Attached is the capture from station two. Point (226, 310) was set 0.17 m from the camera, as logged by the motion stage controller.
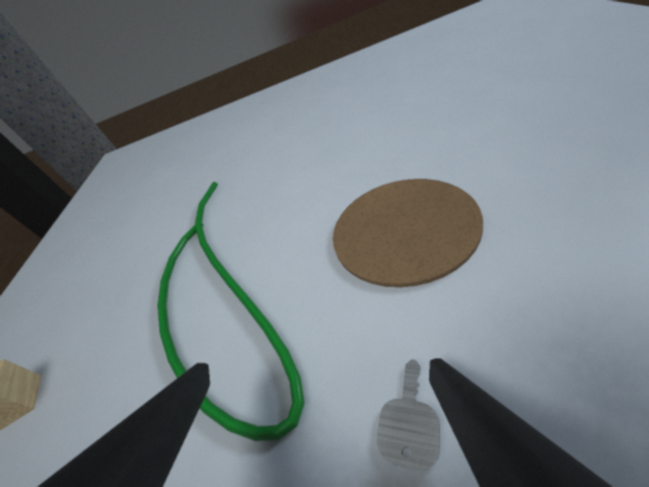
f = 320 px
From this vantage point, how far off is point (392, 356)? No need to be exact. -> 0.13 m
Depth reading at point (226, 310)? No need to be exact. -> 0.17 m
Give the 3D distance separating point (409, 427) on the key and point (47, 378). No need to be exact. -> 0.19 m
